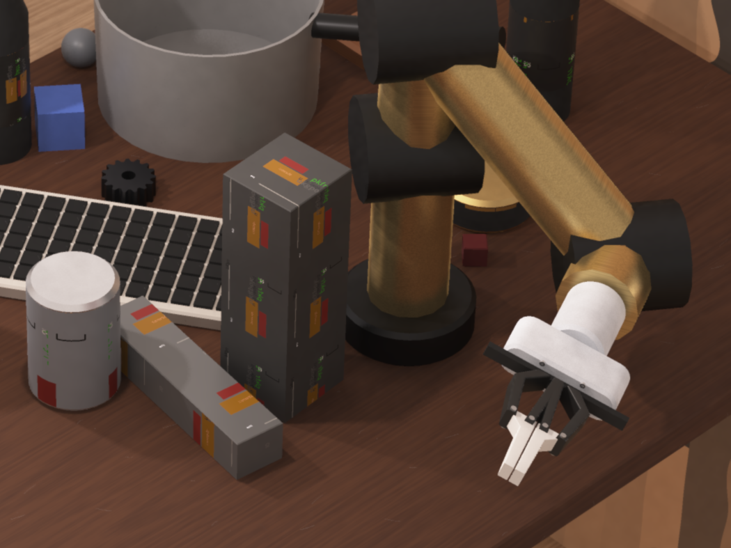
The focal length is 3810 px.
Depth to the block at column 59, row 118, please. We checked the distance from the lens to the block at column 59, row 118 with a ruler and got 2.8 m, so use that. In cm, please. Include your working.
Distance ≈ 280.0 cm (as stated)
So the depth is 280.0 cm.
